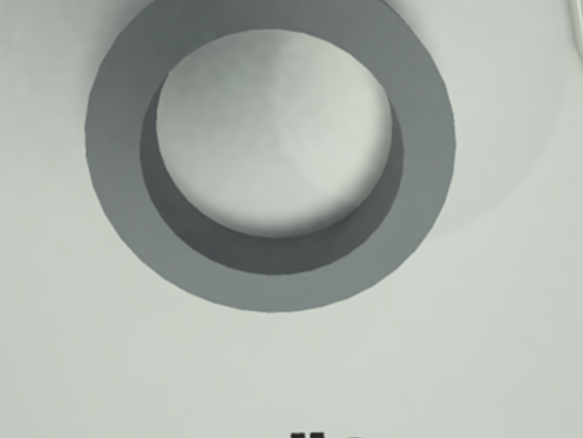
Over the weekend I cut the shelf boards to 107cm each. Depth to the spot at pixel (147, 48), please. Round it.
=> 16cm
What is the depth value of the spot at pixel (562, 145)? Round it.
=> 19cm
